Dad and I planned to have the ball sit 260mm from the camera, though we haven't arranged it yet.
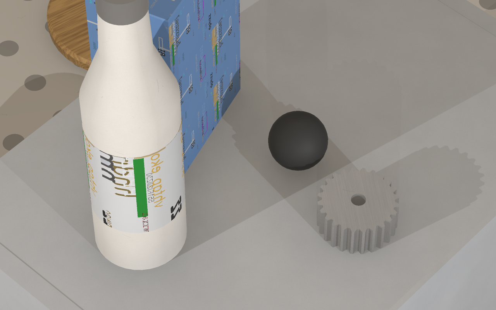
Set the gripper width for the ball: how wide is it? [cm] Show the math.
Distance from the camera ≈ 121.8 cm
Edges: (277, 161), (319, 119)
Apparent span = √((319 − 277)² + (161 − 119)²) = 59 px
Focal length ≈ 1850 px
Physical span = distance from the camera × apparent span ÷ focal length = 121.8 × 59 ÷ 1850 = 3.9 cm
